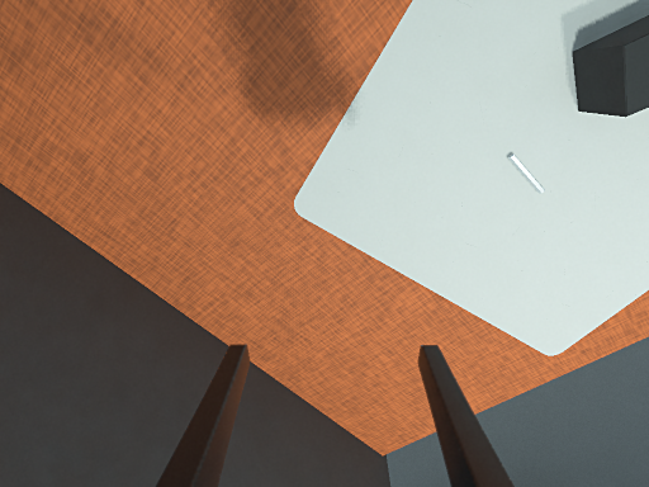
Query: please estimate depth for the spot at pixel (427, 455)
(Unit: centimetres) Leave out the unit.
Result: 164.4
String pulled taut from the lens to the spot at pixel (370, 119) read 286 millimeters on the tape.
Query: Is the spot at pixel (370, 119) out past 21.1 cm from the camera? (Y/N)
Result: Y
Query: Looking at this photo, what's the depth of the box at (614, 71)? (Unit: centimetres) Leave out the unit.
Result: 22.6
